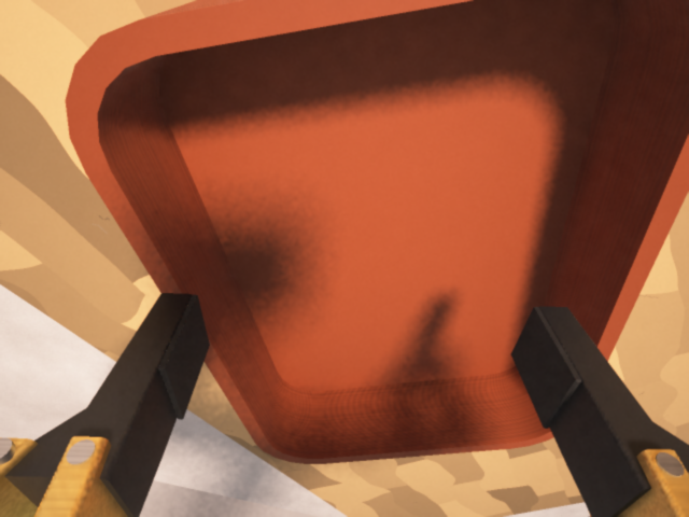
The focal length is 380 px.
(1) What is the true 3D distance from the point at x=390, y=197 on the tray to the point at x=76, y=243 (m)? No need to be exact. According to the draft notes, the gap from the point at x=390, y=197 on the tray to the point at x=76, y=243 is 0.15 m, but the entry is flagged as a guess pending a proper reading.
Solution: 0.14 m
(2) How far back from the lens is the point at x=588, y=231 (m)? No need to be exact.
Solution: 0.14 m
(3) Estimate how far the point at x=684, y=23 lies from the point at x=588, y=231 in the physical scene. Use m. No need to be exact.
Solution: 0.07 m
